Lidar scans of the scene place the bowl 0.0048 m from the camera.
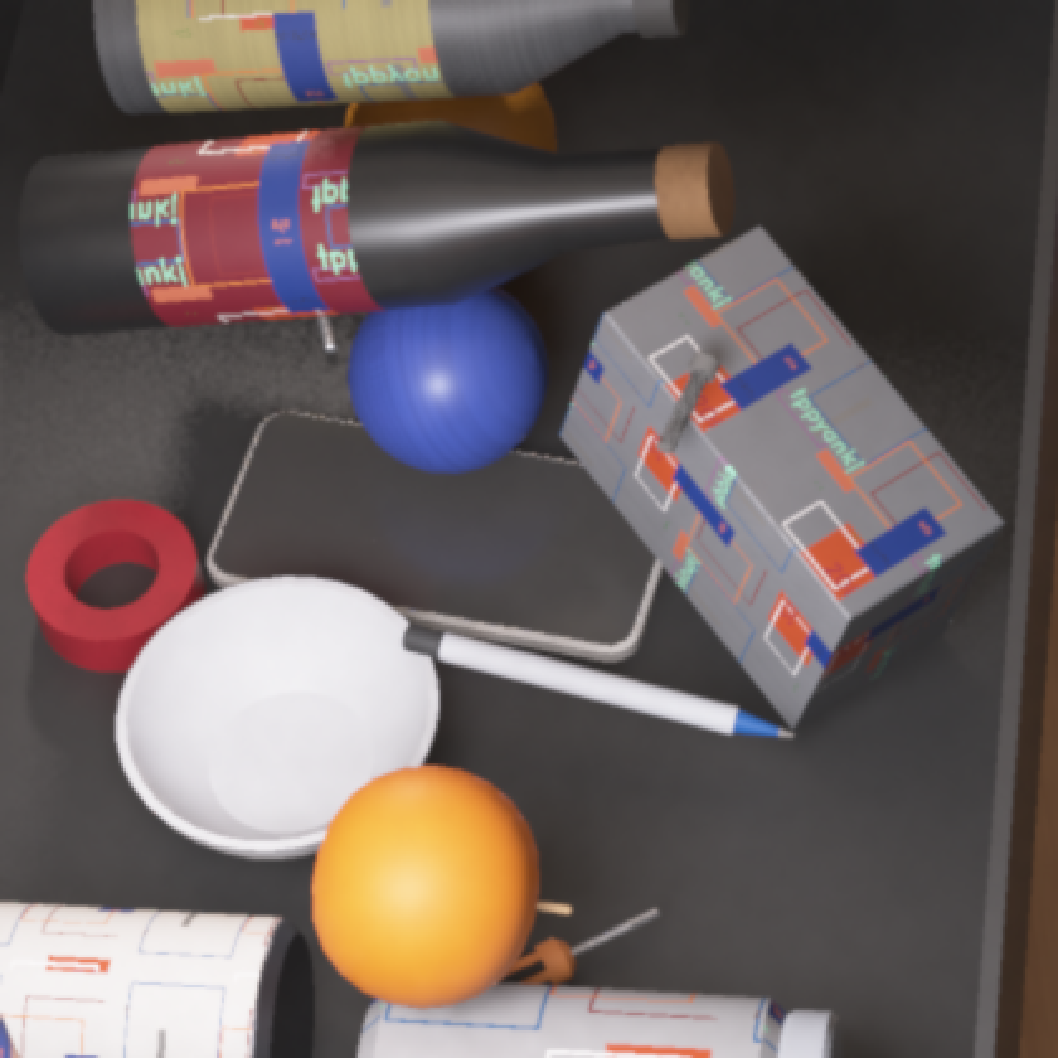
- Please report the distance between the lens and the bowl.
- I think there's been a mix-up: it looks like 1.45 m, not 0.0048 m.
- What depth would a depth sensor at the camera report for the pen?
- roughly 1.41 m
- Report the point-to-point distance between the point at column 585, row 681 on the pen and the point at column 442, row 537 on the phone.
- roughly 0.1 m
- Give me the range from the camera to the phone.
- roughly 1.48 m
